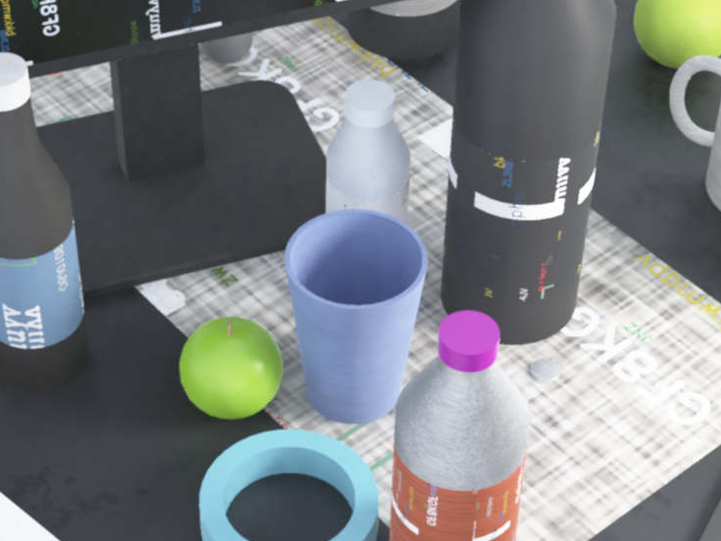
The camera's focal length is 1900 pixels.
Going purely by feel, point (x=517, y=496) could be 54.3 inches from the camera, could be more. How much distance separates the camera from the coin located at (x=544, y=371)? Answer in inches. 46.7 inches
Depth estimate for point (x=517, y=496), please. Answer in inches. 39.4 inches
